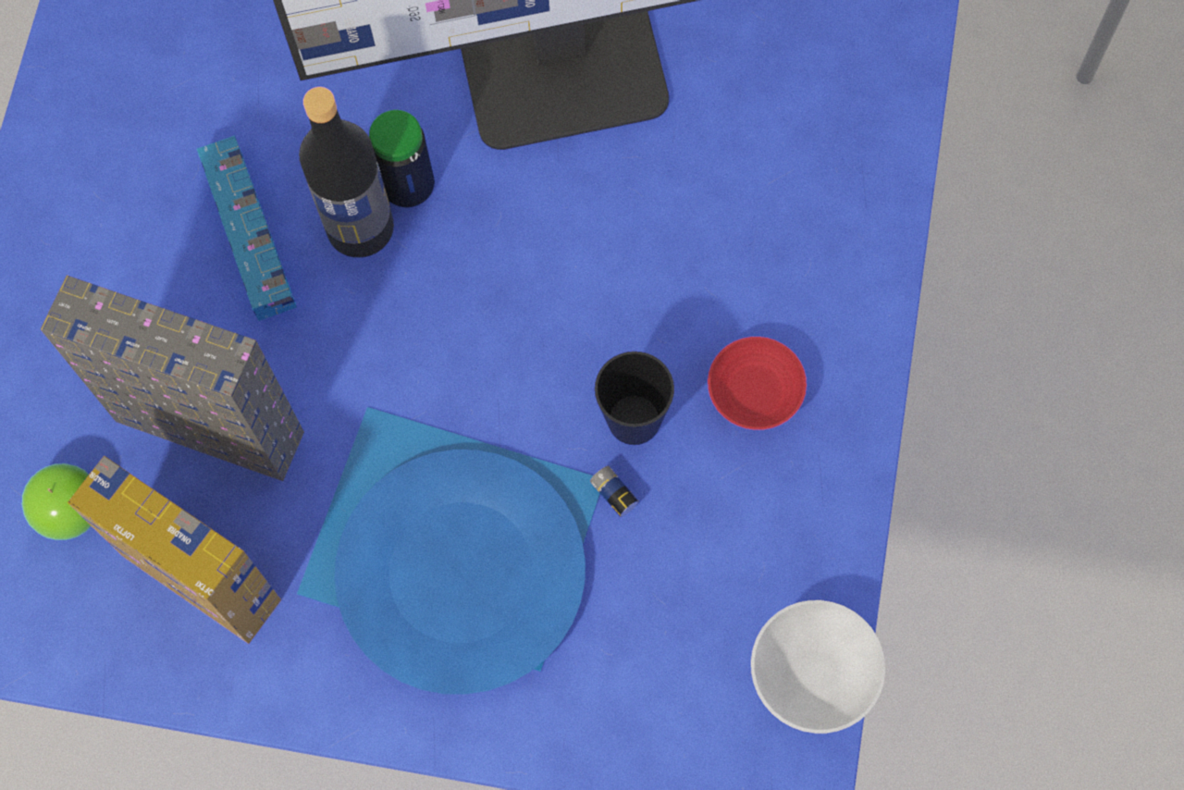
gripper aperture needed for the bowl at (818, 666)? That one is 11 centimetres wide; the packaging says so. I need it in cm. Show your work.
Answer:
Physical size = 11.0 cm (your figure)
So the width is 11.0 cm.
